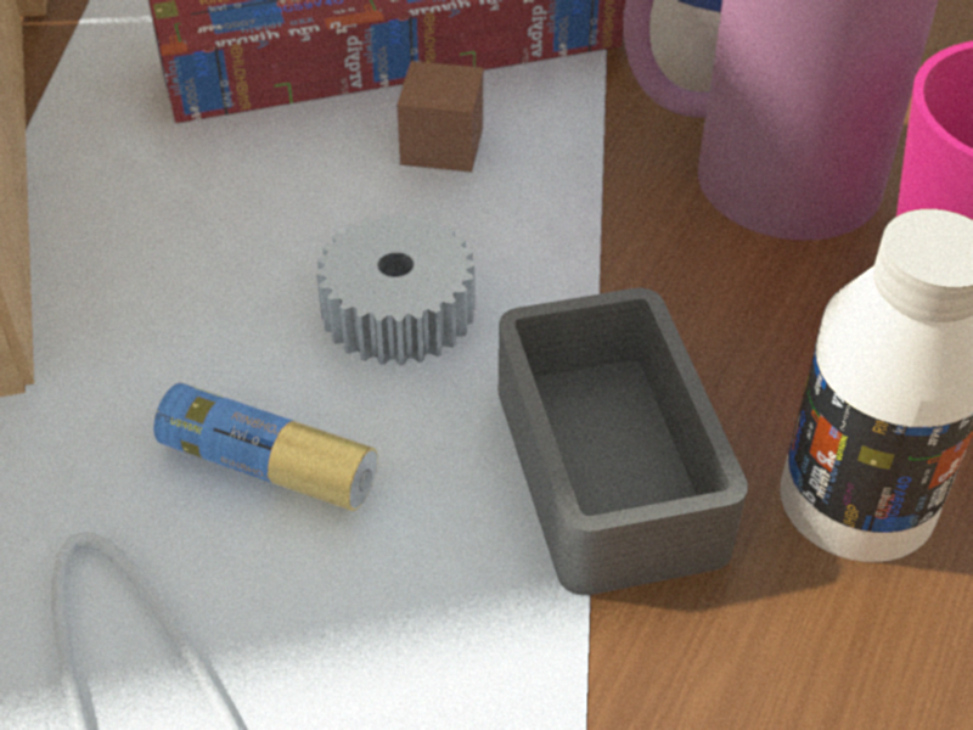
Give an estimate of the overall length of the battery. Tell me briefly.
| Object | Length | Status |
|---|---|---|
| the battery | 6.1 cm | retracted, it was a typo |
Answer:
7.3 cm.
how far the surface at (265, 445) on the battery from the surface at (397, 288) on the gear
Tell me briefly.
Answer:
Somewhere around 7.7 cm.
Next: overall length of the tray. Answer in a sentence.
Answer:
I make the tray about 9.7 cm.
